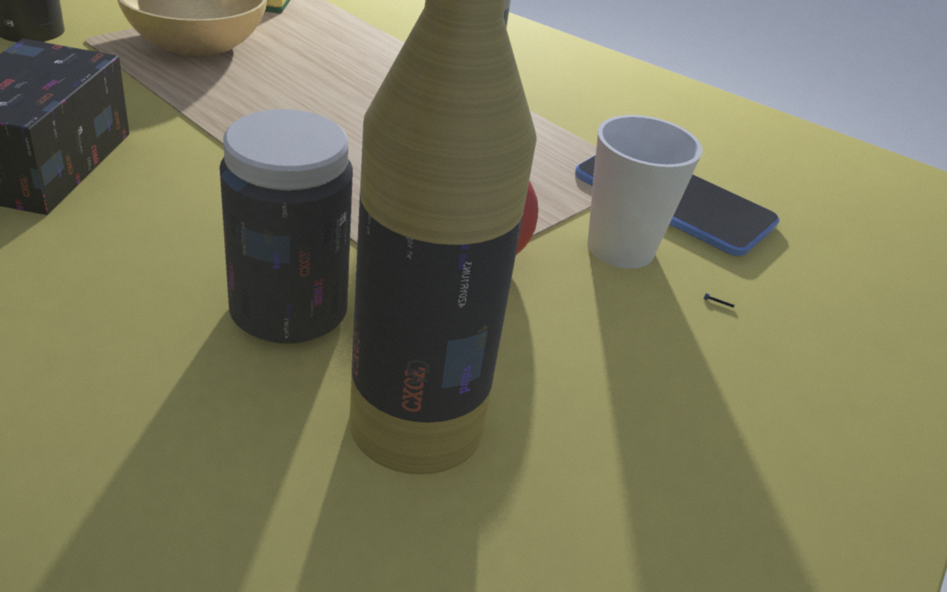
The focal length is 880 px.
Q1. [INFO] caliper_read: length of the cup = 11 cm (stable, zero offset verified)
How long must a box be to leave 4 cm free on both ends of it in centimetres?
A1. 19 cm

